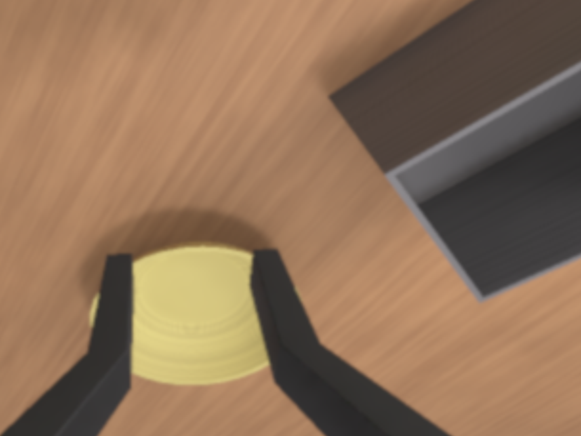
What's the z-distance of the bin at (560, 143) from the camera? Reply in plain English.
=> The z-distance from the camera to the bin at (560, 143) is 0.288 m.
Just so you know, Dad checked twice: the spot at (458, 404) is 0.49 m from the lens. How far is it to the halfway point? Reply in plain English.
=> That would be 0.245 m.
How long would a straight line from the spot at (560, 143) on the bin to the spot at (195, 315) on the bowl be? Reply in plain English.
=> Straight-line distance, the spot at (560, 143) on the bin to the spot at (195, 315) on the bowl: 0.243 m.
